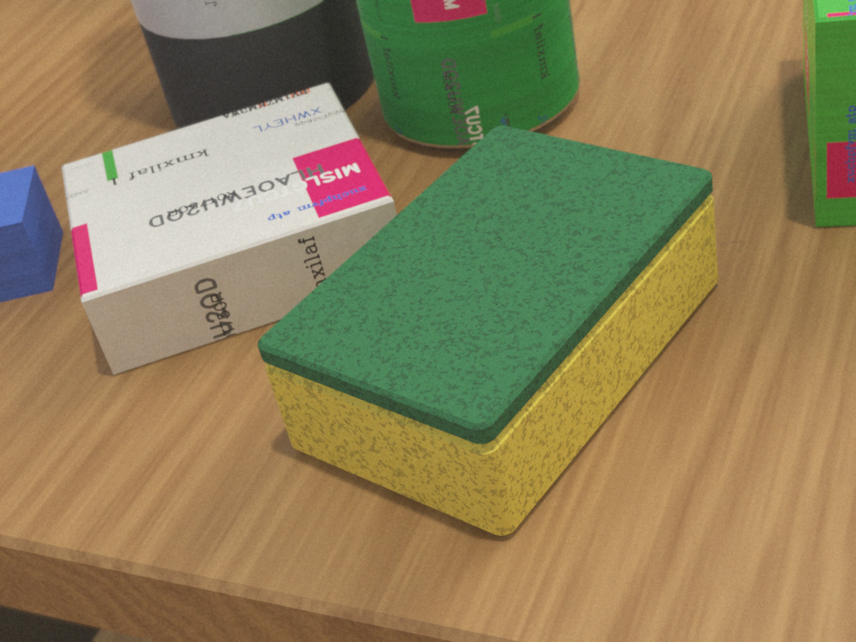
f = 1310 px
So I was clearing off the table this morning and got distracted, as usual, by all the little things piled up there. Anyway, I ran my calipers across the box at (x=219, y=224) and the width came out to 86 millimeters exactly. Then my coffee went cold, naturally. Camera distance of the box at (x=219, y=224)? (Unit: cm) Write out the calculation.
True size ≈ 8.6 cm, as given
Opposite edges: (77, 273), (378, 174)
Apparent size = sqrt((378 - 77)^2 + (273 - 174)^2) = 317 px
Depth = focal length * true size / apparent size = 1310 * 8.6 / 317 = 35.5 cm
